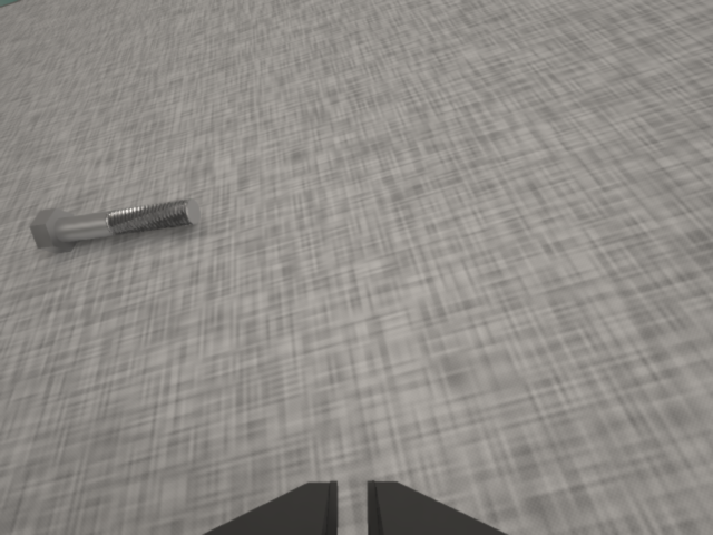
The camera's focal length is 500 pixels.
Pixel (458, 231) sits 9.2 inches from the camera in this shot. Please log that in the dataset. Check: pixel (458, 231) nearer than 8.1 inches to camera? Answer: no
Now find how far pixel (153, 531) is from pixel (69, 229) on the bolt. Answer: ~7.1 inches
